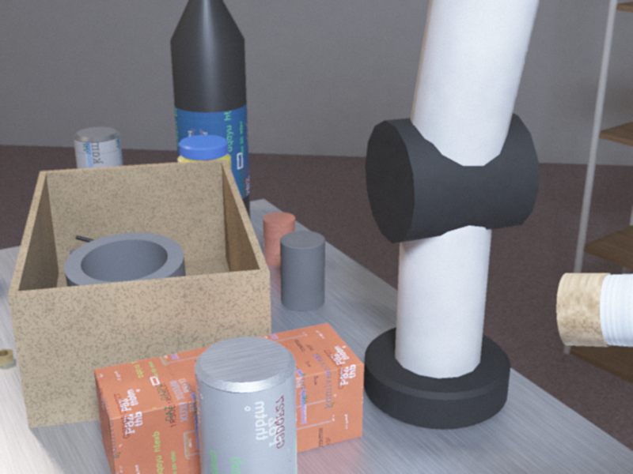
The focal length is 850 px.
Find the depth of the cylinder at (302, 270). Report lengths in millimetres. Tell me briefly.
857 millimetres from the camera.
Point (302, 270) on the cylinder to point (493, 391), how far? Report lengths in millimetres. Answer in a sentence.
It's about 248 millimetres.
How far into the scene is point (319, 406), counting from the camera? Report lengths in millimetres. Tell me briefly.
Maybe 653 millimetres.
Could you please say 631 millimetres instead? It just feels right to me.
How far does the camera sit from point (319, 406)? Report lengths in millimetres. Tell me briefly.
653 millimetres.
